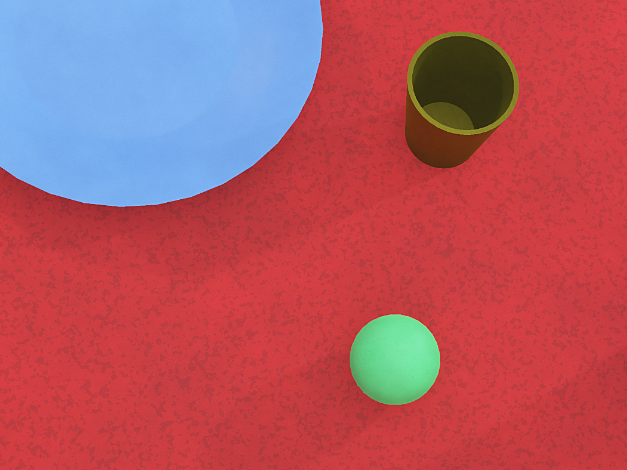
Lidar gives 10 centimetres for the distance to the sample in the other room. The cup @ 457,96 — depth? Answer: 103.1 centimetres
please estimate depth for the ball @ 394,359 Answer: 92.9 centimetres
